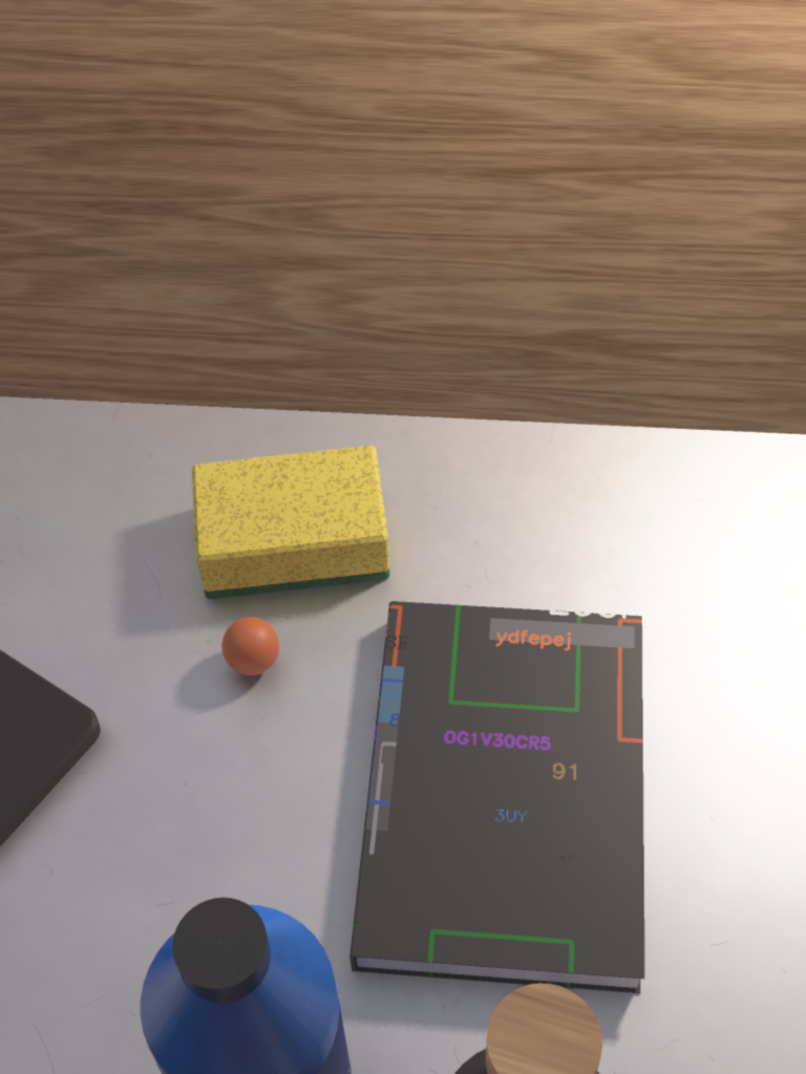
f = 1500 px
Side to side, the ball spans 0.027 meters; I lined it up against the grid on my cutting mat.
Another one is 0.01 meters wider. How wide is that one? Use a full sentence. Going by the figure you gave, it's 0.037 meters.
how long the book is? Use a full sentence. The overall length of the book works out to 0.179 meters.
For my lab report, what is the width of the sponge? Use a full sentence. The sponge has a width of 0.093 meters.
